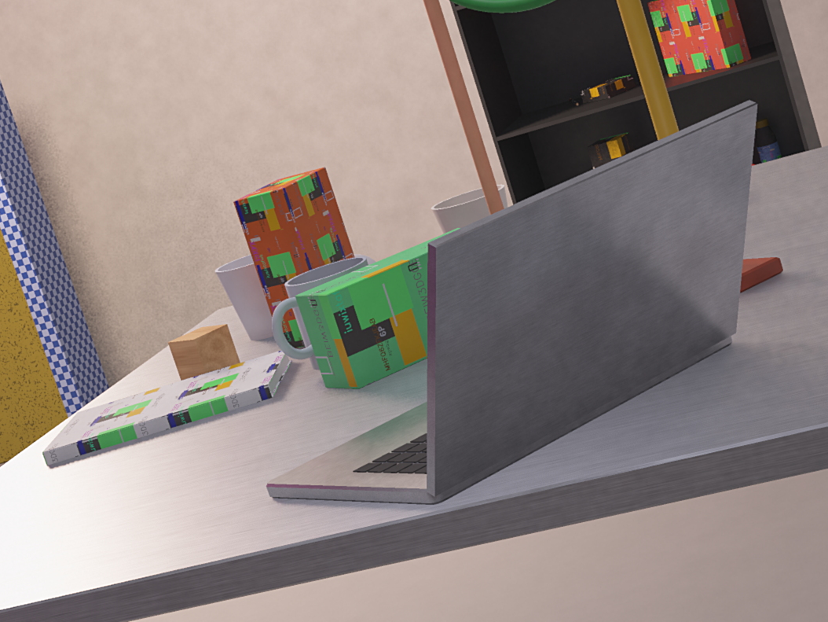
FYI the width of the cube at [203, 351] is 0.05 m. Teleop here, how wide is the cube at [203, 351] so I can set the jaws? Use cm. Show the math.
True size ≈ 5.0 cm (given)
So the width is 5.0 cm.
